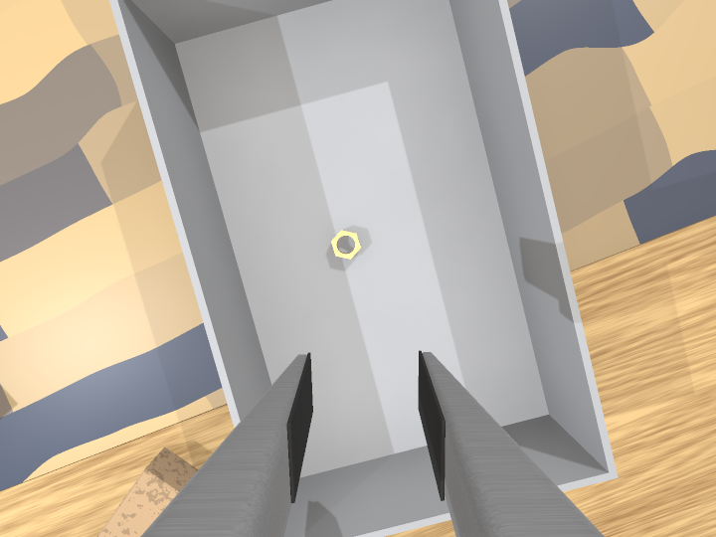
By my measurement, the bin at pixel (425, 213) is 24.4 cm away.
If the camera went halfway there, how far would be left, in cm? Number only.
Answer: 12.2
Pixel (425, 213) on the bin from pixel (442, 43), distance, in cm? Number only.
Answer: 8.2
